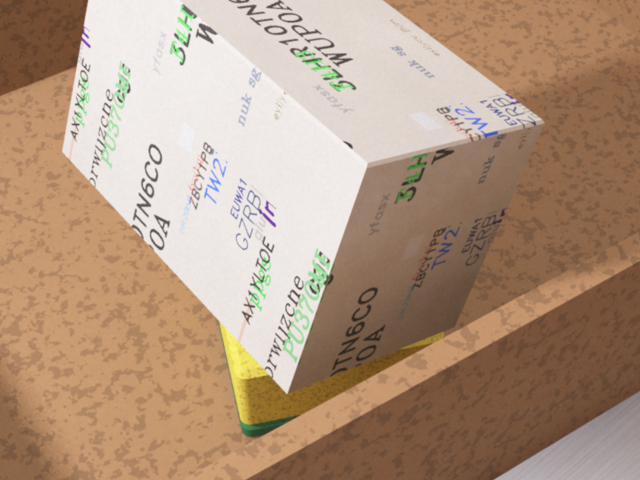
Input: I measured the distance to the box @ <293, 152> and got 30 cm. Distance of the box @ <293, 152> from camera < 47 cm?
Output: Yep.
